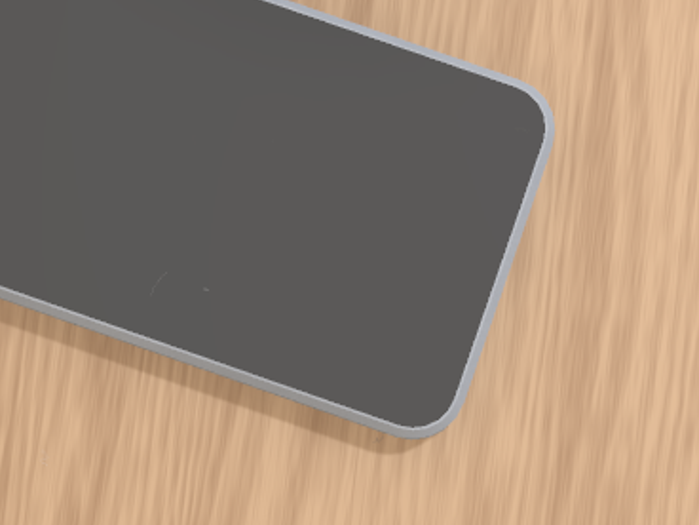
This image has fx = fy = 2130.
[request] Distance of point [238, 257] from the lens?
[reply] 408 mm
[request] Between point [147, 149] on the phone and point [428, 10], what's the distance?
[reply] 62 mm
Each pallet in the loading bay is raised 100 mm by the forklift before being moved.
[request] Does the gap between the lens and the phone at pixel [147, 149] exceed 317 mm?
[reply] Yep
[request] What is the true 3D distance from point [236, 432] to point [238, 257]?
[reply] 34 mm
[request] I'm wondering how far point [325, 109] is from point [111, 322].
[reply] 58 mm
